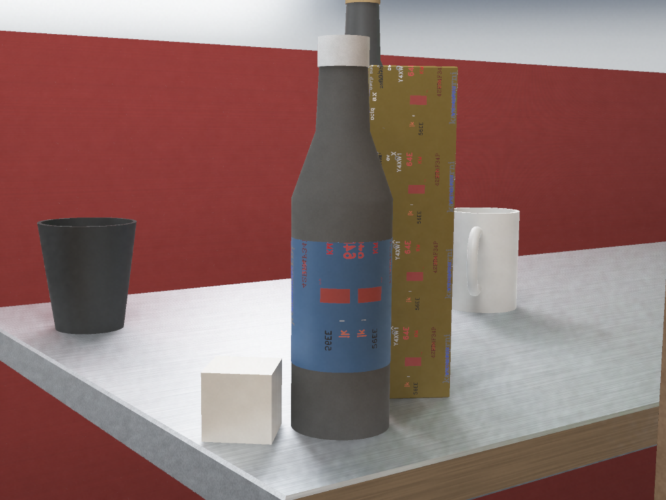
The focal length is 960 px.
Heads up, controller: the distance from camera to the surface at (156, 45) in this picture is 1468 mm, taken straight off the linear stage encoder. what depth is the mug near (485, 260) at Approx. 1090 mm
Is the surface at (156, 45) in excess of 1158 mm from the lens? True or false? True
